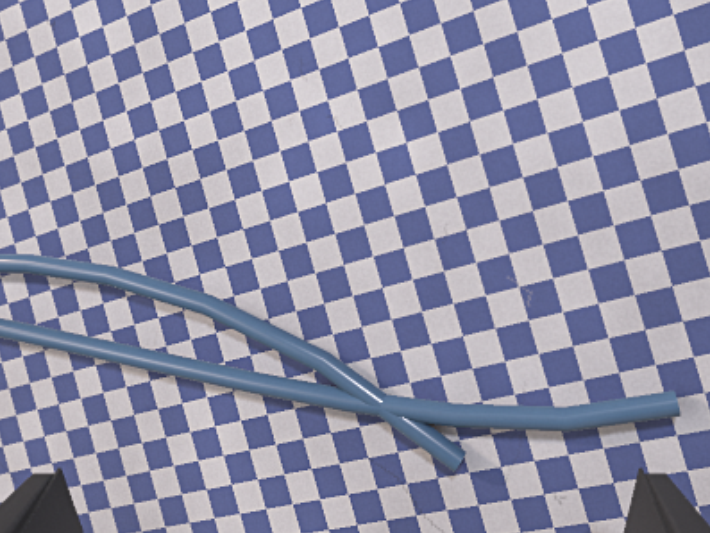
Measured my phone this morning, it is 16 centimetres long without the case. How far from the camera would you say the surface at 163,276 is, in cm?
Around 18.1 cm.
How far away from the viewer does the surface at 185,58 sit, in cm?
Maybe 17.1 cm.
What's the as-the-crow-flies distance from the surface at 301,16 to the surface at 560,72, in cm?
6.6 cm
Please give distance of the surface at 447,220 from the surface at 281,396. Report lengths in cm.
Roughly 6.2 cm.
